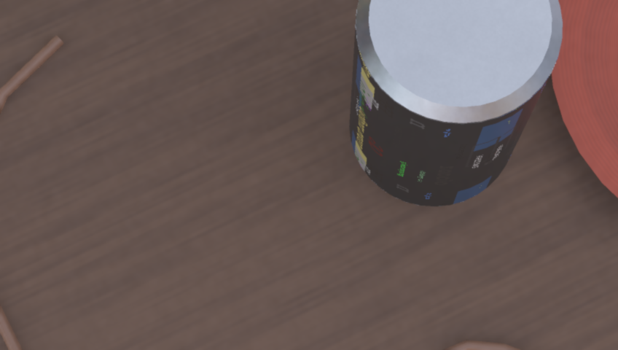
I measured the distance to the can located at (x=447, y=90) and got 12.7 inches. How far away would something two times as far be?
25.4 inches
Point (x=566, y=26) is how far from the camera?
16.2 inches
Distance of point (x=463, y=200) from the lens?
15.9 inches
